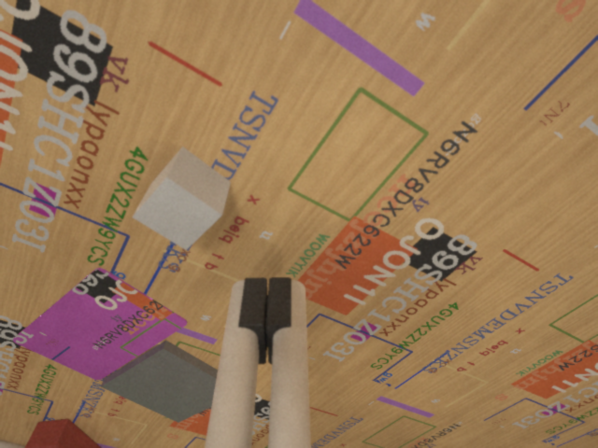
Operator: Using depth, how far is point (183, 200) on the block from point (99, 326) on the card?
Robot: approx. 11.8 centimetres
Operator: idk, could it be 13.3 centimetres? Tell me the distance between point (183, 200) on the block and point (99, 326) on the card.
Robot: approx. 11.8 centimetres
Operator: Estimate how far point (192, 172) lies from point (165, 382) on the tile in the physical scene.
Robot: approx. 15.1 centimetres
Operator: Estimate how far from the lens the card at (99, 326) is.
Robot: approx. 20.4 centimetres
